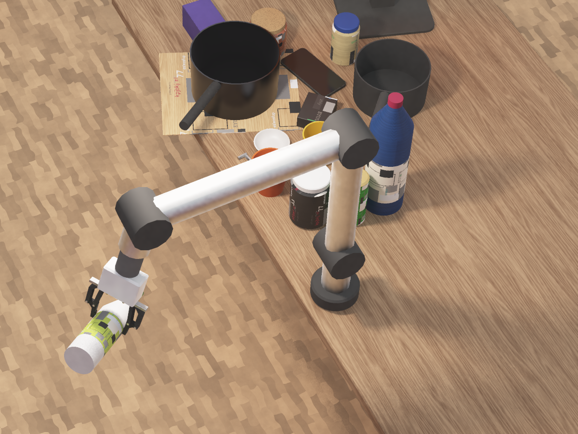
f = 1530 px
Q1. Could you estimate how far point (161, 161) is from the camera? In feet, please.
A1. About 13.5 feet.

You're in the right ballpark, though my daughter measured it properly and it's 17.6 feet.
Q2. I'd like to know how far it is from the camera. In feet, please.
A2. 17.6 feet.

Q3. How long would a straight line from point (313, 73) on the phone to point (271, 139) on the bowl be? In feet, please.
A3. About 1 foot.

